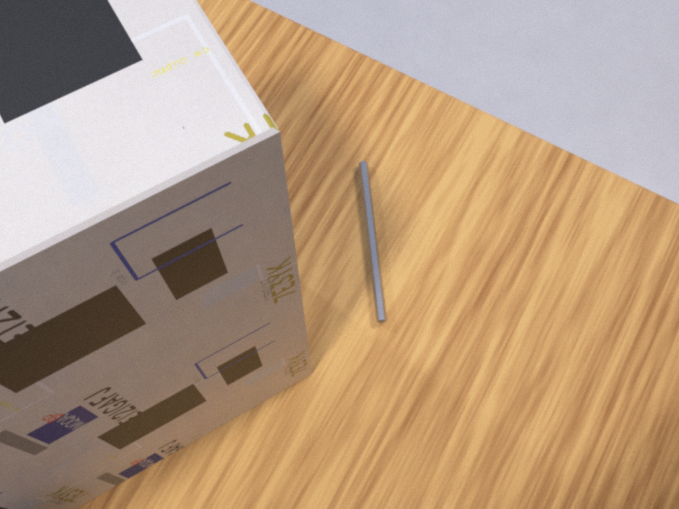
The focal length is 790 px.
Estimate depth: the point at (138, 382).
Measured from the camera, the point at (138, 382) is 0.187m away.

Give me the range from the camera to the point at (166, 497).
Measured from the camera, the point at (166, 497) is 0.261m away.

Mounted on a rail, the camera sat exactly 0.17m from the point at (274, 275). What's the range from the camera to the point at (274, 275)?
The distance between the lens and the point at (274, 275) is 0.17m.

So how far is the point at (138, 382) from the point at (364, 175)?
The vector from the point at (138, 382) to the point at (364, 175) has a length of 0.137m.

